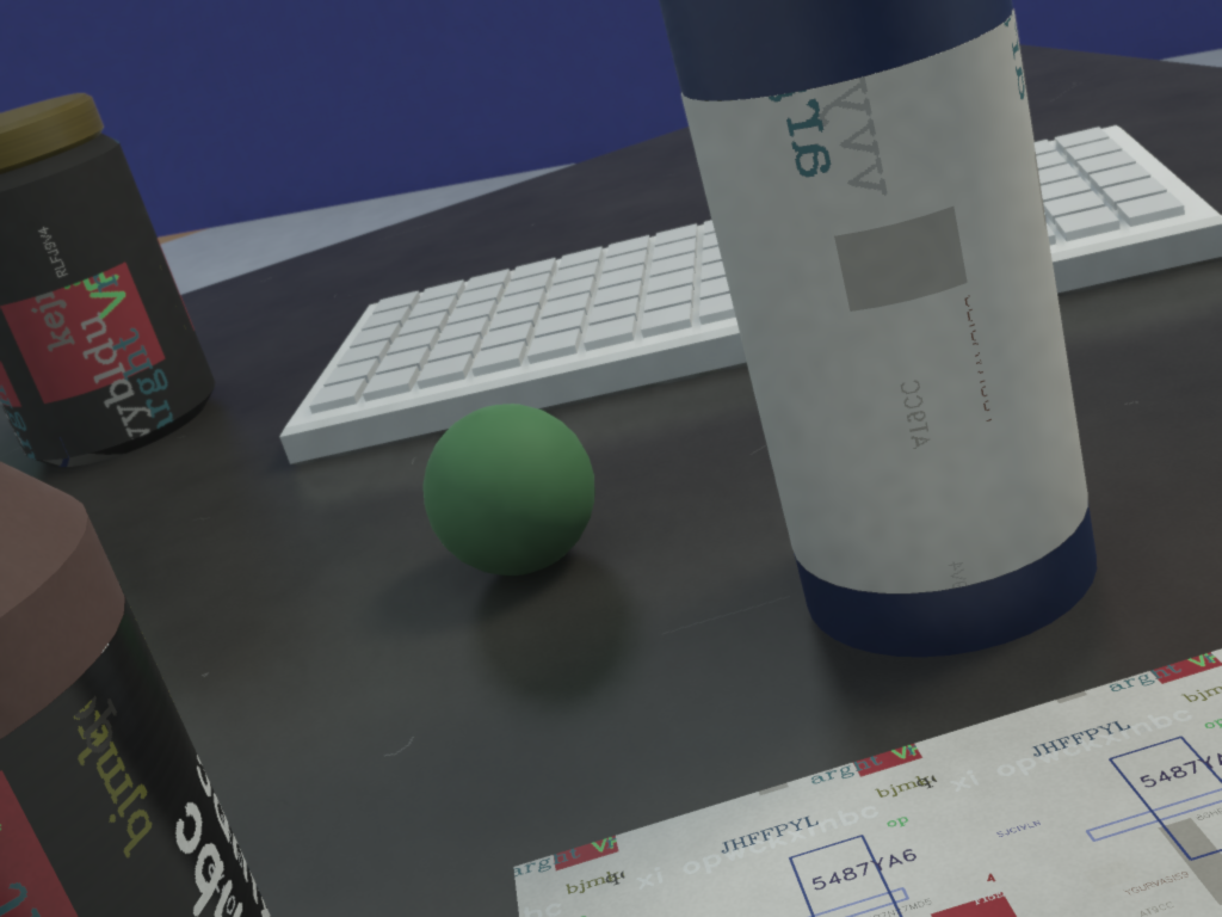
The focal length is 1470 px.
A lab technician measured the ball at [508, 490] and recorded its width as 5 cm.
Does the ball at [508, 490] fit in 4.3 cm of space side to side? No
